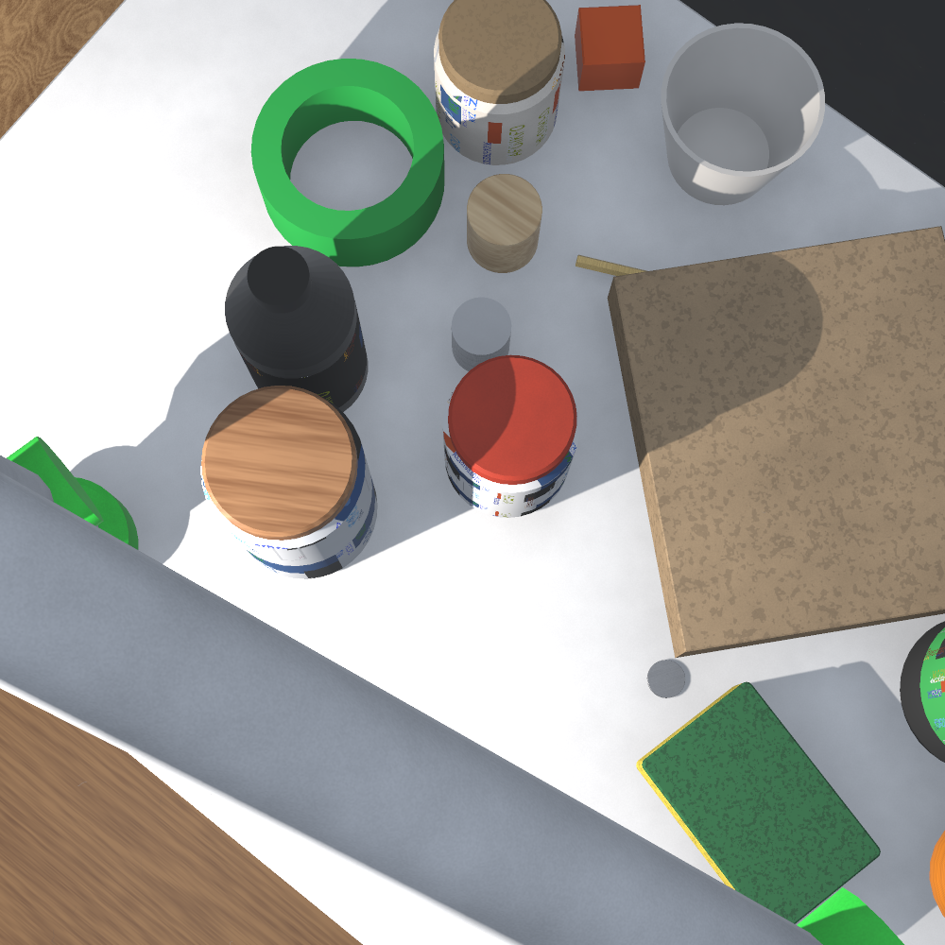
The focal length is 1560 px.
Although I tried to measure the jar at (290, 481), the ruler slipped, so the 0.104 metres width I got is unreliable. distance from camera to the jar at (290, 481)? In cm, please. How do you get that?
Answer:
True size ≈ 8.1 cm
Edges: (233, 535), (353, 425)
Apparent size = √((353 - 233)² + (535 - 425)²) = 163 px
Distance = focal length · true size / apparent size = 1560 · 8.1 / 163 = 77.5 cm
